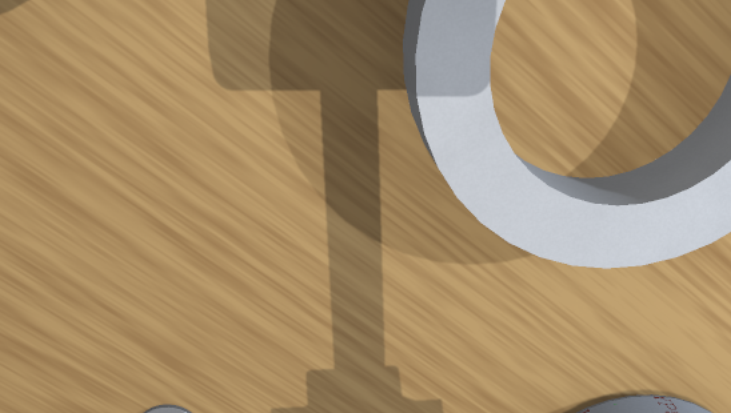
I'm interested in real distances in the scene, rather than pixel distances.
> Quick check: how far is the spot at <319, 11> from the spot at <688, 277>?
14 cm
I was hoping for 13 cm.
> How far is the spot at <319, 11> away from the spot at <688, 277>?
14 cm
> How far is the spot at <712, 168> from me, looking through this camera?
20.5 cm
